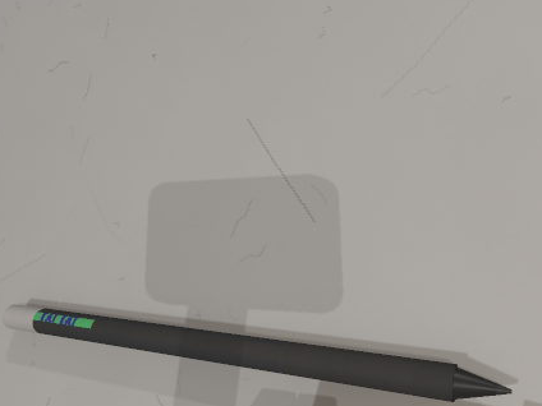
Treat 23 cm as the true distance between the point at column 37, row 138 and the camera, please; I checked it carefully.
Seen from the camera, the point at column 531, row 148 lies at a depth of 13.3 cm.
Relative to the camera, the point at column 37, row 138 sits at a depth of 23 cm.
